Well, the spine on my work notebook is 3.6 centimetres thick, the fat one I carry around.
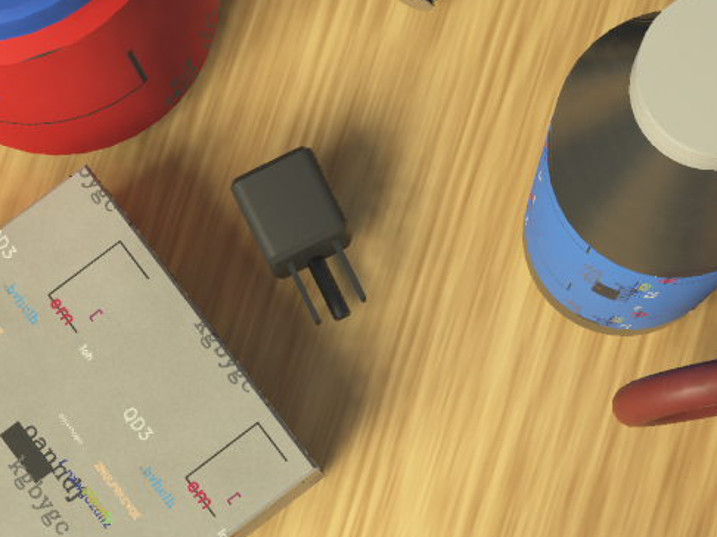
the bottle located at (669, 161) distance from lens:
35.4 centimetres
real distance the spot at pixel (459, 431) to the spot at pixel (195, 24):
12.3 centimetres
